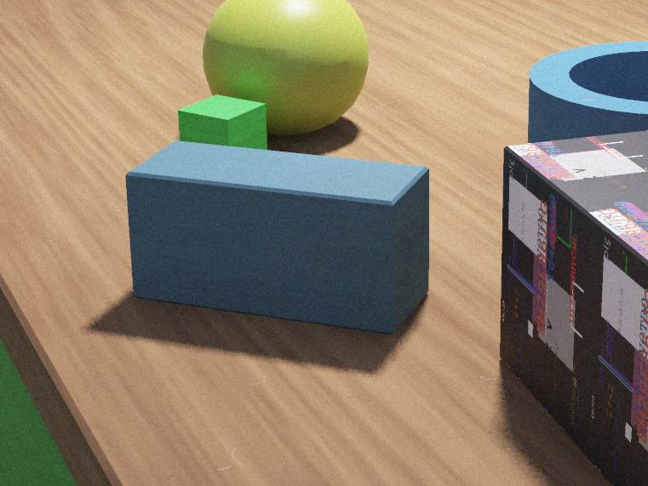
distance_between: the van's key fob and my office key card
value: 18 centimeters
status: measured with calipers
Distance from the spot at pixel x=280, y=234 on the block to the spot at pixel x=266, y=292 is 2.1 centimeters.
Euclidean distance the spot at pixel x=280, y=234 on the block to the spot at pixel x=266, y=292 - 2.1 centimeters
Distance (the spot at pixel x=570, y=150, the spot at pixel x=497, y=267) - 10.2 centimeters
